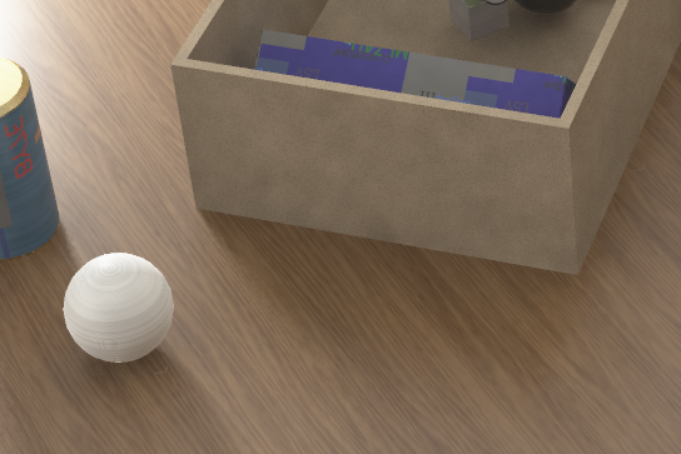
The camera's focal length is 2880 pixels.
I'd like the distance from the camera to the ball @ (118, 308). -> 172 centimeters
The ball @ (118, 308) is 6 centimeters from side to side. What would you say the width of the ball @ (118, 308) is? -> 6 centimeters
